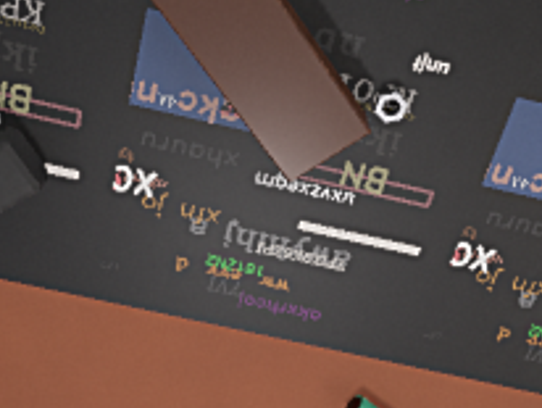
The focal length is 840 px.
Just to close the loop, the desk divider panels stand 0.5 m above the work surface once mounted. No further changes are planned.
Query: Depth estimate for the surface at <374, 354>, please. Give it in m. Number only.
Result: 0.455
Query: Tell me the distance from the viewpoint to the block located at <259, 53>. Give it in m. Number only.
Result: 0.354
